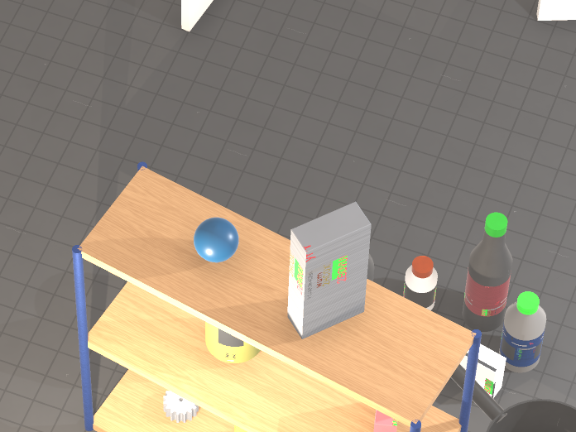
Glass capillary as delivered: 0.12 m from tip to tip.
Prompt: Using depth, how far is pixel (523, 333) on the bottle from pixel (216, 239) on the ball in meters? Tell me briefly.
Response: My estimate is 0.59 m.

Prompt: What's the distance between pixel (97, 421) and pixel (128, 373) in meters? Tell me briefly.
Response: About 0.09 m.

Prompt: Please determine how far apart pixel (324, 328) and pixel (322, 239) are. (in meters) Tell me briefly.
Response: Straight line: 0.19 m.

